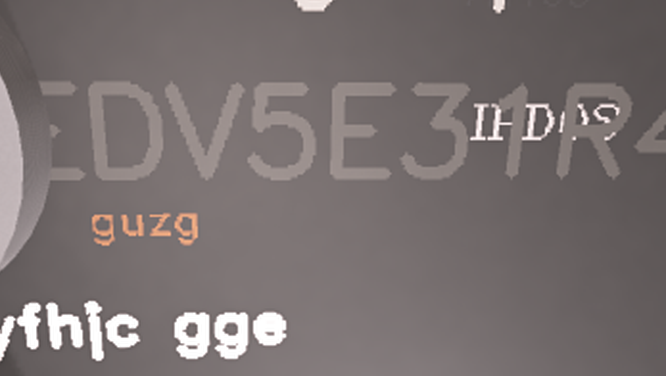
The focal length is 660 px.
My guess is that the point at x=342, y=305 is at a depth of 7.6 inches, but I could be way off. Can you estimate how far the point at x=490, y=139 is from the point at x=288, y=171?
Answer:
about 2.3 inches
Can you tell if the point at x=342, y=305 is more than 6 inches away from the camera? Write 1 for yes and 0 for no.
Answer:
1
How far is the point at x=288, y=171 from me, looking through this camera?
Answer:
about 7.4 inches
